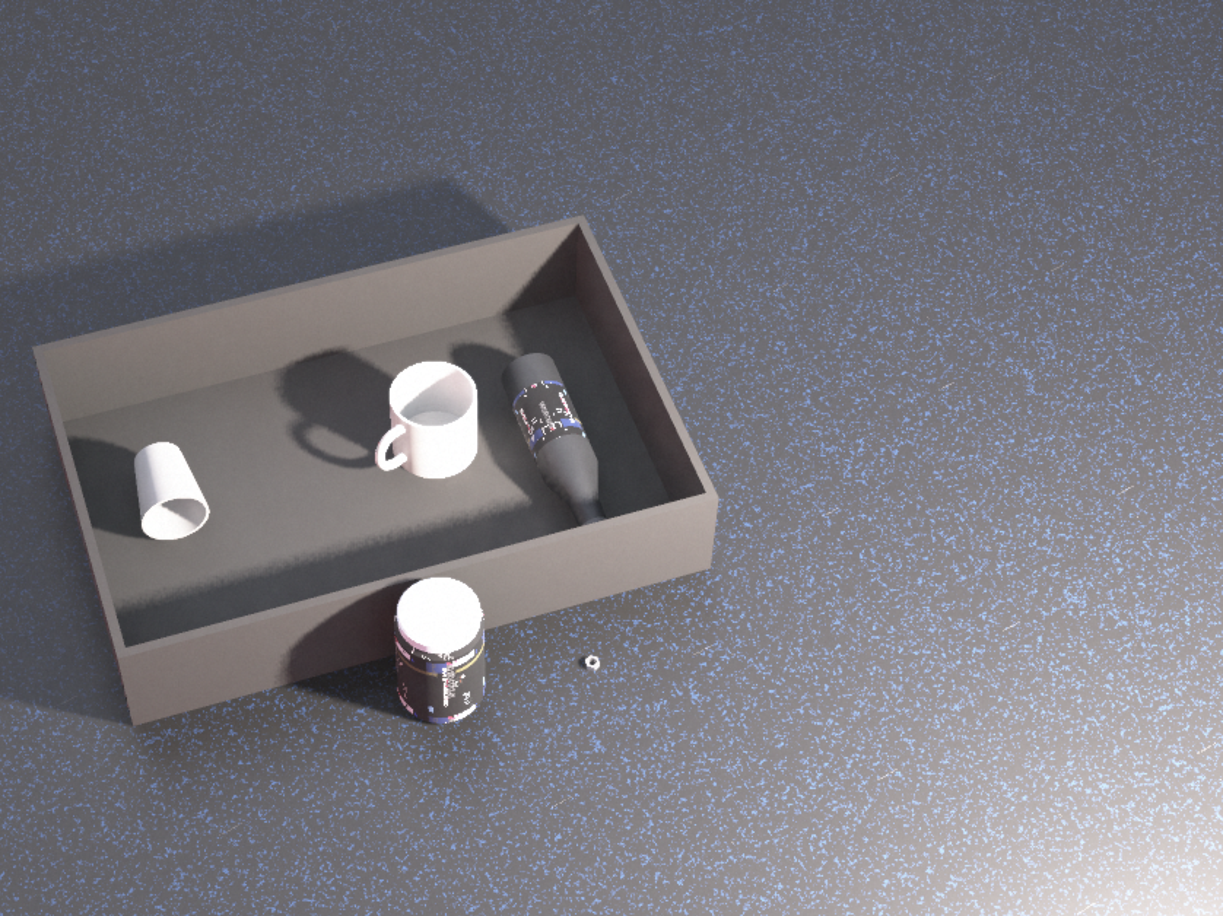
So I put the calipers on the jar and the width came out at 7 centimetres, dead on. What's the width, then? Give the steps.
Actual span = 7.0 cm (given)
So the width is 7.0 cm.
